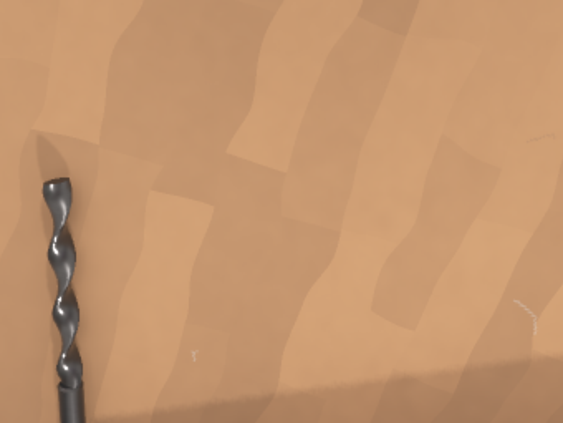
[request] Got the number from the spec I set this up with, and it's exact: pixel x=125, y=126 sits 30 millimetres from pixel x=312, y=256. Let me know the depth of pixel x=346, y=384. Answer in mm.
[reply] 122 millimetres
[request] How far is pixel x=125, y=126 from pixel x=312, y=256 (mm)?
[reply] 30 millimetres
